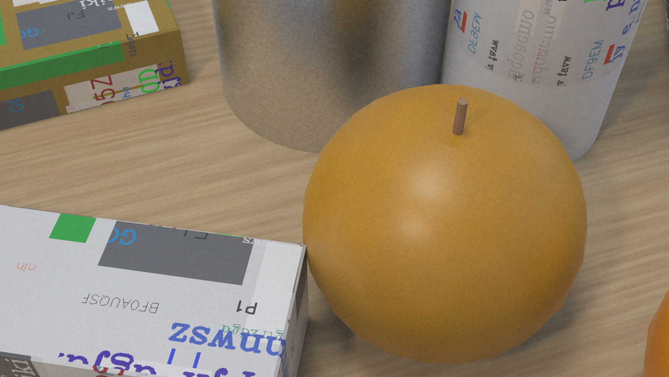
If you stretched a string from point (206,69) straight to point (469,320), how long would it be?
17 cm
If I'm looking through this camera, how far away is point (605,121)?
29.6 cm
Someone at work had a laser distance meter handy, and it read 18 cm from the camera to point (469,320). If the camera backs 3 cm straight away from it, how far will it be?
21 cm
